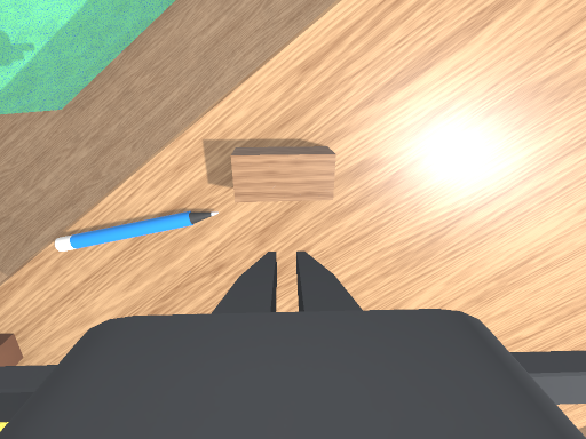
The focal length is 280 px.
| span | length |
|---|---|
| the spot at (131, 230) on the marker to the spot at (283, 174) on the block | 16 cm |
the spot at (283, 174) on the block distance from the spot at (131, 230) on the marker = 16 cm
